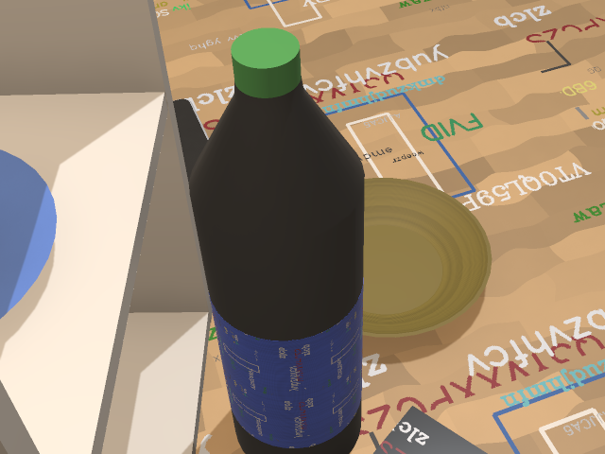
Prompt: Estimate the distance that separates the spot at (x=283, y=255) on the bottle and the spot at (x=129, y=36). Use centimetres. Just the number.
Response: 15.9

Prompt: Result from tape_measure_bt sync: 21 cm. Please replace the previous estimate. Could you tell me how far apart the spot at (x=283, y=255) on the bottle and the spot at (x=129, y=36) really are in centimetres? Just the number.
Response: 21

